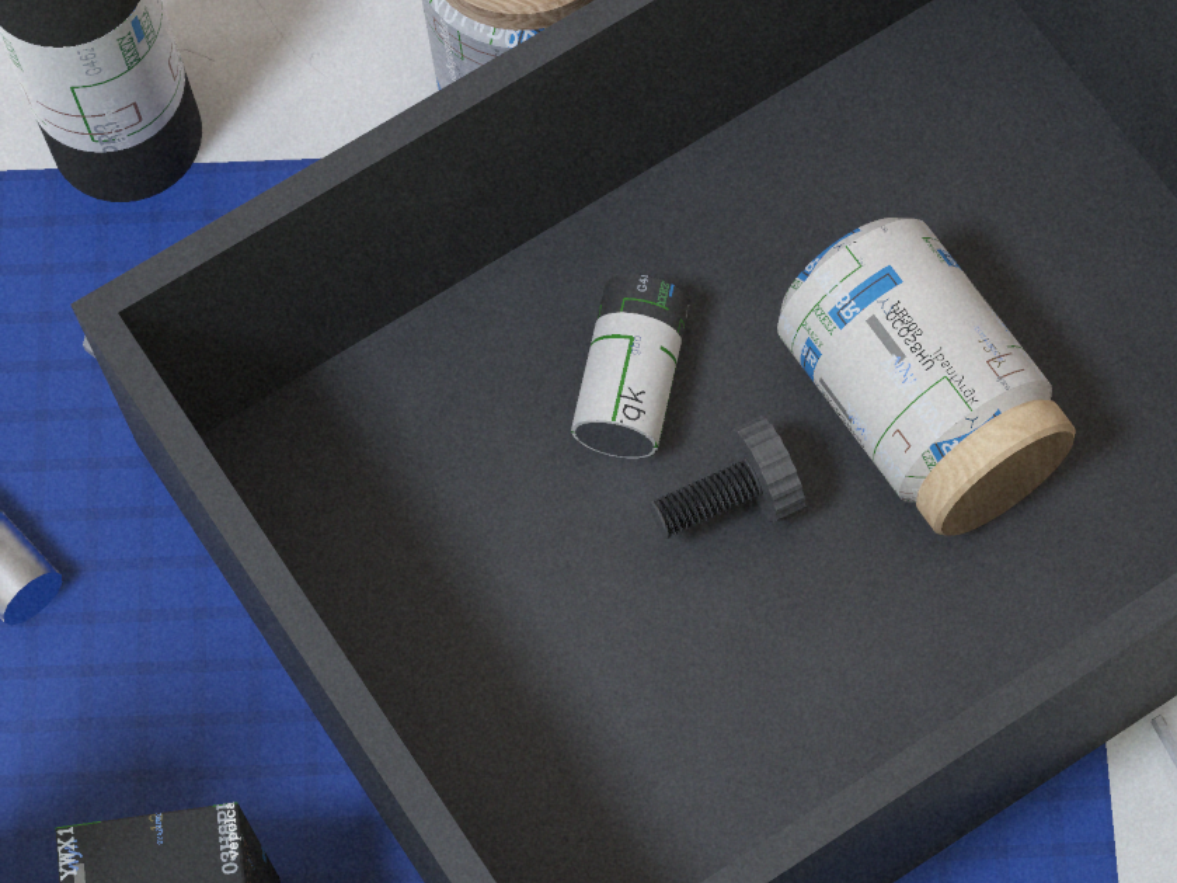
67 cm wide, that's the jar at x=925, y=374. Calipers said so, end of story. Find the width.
About 67 millimeters, going by the photo. Is 67 cm a typo?

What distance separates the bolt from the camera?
1062 millimeters.

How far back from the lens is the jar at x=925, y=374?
1031 millimeters.

